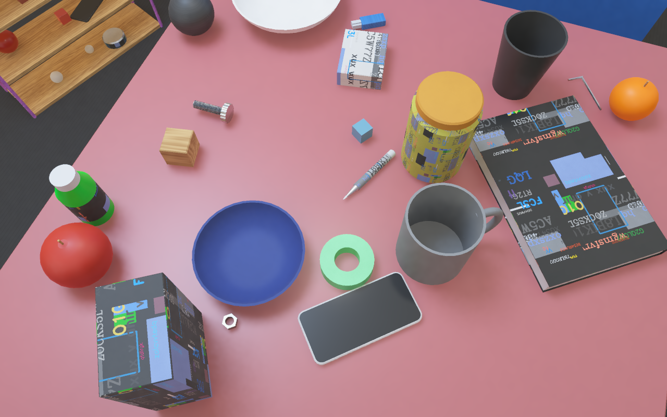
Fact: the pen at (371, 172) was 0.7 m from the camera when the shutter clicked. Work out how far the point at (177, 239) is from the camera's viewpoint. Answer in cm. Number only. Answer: 67
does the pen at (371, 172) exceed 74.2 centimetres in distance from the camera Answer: No.
